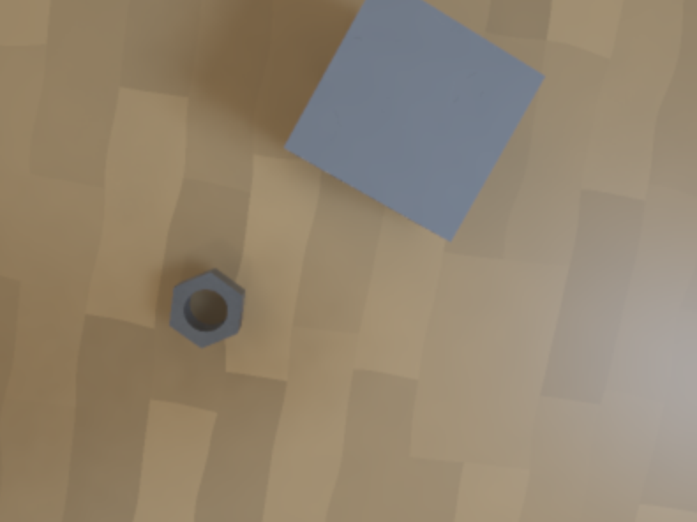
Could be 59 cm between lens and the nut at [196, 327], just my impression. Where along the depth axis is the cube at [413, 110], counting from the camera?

approximately 14.1 cm

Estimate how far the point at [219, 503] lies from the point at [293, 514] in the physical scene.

approximately 1.9 cm

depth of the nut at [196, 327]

approximately 17.6 cm

